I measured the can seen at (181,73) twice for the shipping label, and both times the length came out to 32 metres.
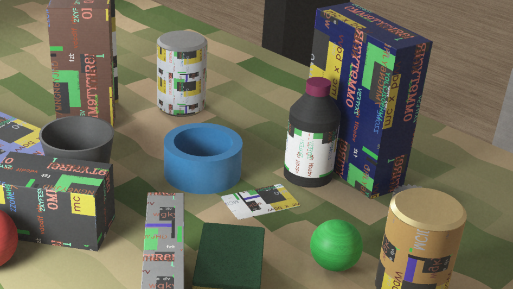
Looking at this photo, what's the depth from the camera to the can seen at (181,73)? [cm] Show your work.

32 metres can't be right, so I'll go by the picture.
True span ≈ 12.5 cm
Opposite edges: (182, 30), (182, 116)
Span in the image = 116 - 30 = 86 px
Focal length ≈ 760 px
Depth = focal length * true span / span in the image = 760 * 12.5 / 86 = 110.5 cm
